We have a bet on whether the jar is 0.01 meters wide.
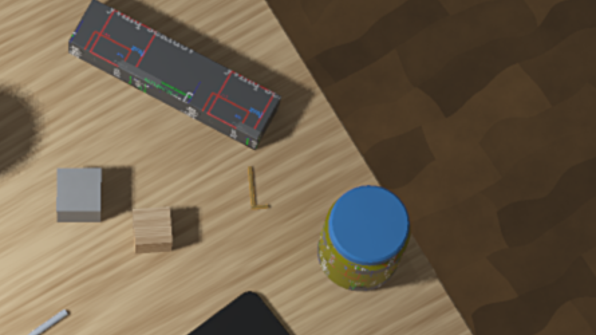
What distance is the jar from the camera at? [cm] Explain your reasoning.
Physical size ≈ 7.0 cm
Endpoints: (324, 225), (403, 251)
Size in pixels = √((403 - 324)² + (251 - 225)²) = 83 px
Focal length ≈ 2710 px
Distance = focal length · physical size / size in pixels = 2710 · 7.0 / 83 = 228.6 cm
